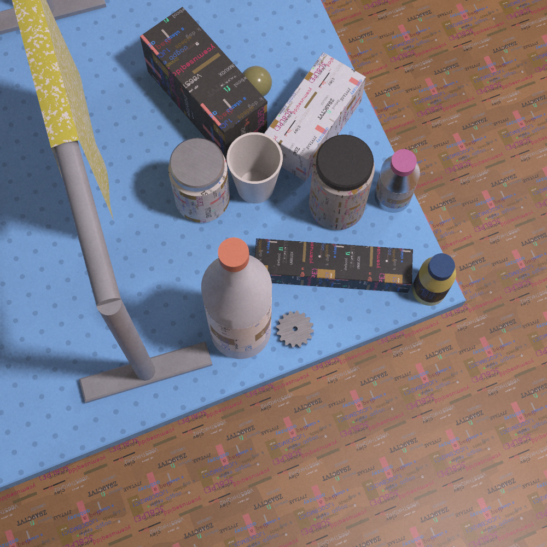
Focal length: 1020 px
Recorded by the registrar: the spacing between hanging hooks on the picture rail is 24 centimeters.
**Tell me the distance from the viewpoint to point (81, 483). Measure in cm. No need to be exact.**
212 centimeters.

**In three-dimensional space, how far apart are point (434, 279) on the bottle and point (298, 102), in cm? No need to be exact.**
29 centimeters.

